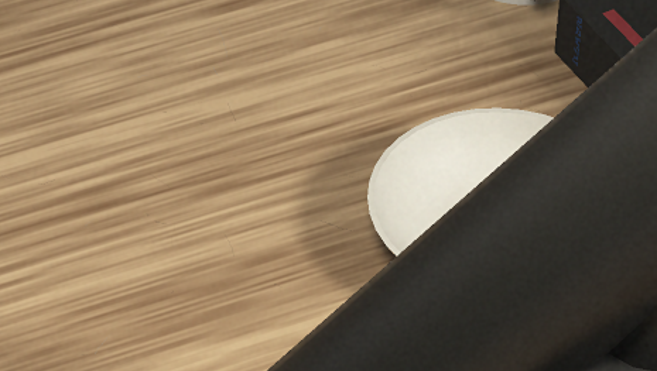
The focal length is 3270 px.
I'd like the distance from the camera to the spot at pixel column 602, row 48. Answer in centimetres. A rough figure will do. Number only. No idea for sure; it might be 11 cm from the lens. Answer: 165
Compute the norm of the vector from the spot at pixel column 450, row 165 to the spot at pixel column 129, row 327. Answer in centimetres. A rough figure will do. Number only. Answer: 19
